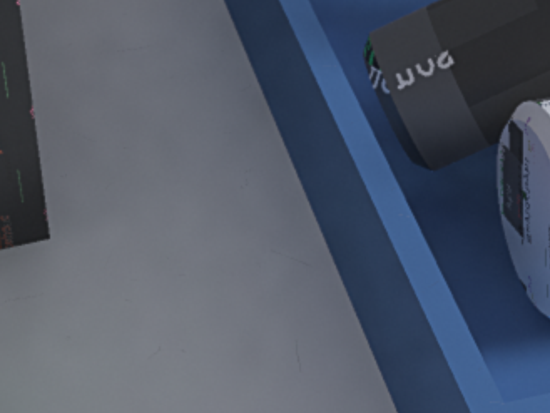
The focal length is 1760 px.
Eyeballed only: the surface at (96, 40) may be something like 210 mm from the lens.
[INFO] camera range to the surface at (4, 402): 671 mm
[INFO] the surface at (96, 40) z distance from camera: 845 mm
